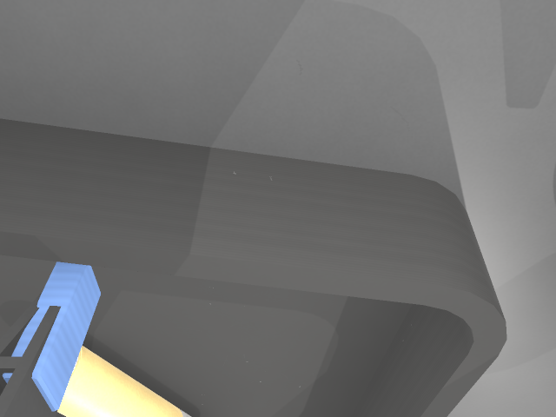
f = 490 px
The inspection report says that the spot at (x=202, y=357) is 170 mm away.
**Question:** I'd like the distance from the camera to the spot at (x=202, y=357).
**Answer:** The camera is 170 mm from the spot at (x=202, y=357).

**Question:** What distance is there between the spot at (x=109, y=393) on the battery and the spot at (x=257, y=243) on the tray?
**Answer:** 101 mm

